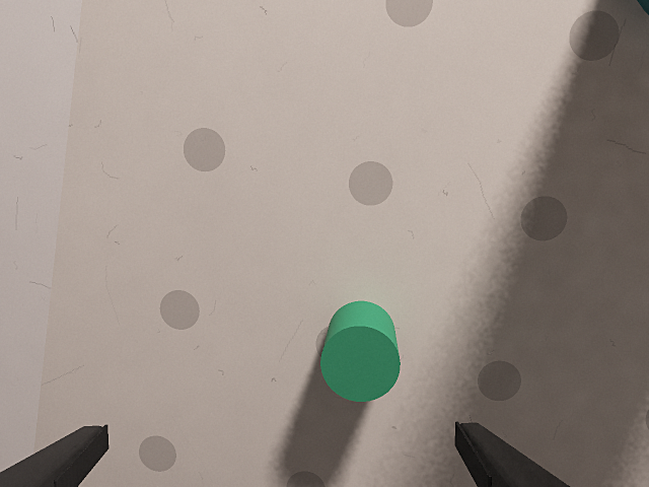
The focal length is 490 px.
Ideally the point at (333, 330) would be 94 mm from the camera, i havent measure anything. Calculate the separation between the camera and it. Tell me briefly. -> Looks like 145 mm.
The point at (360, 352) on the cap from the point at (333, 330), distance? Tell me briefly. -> Estimated: 11 mm.
